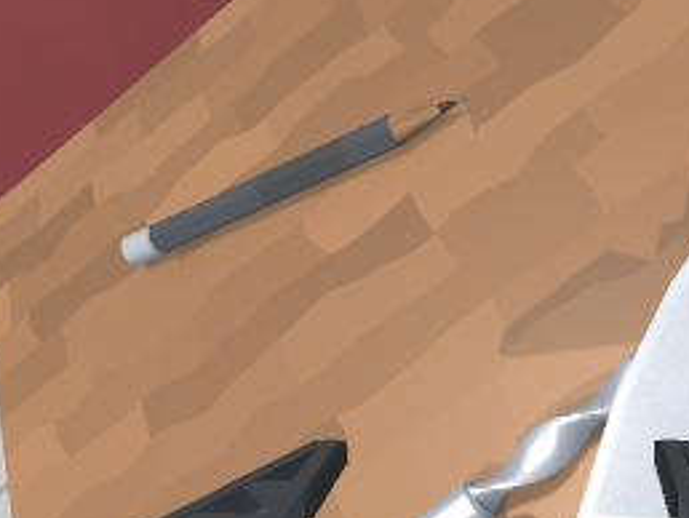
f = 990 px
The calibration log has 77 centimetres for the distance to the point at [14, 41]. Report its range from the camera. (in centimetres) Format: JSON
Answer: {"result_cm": 77}
